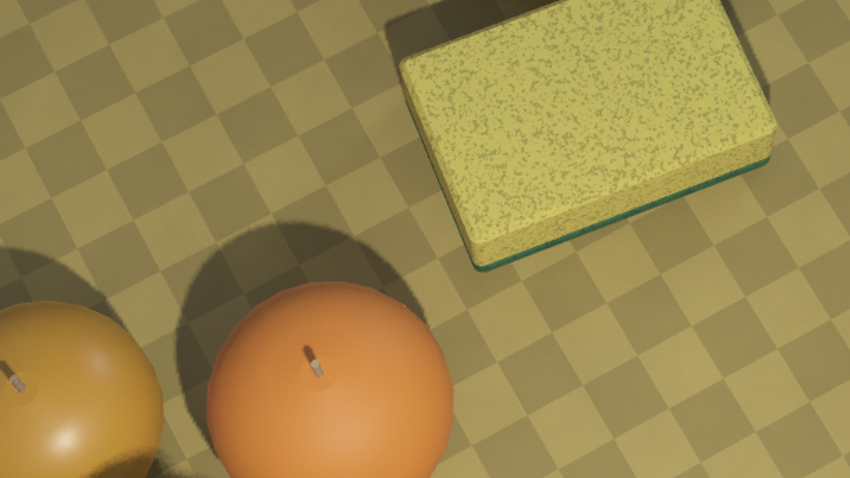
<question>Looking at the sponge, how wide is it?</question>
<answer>7 centimeters.</answer>
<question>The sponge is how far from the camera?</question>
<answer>75 centimeters.</answer>
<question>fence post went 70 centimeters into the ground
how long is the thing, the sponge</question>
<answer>11 centimeters.</answer>
